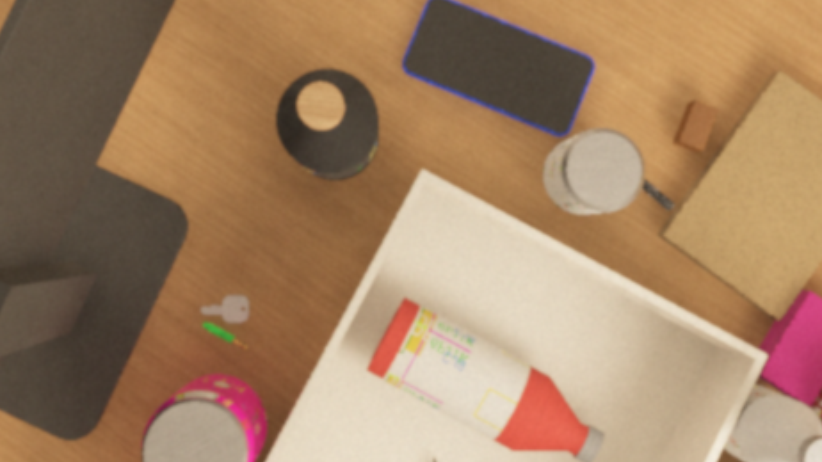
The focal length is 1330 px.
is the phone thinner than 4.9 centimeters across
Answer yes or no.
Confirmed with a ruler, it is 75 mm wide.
No.
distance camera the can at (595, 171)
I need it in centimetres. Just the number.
103.6
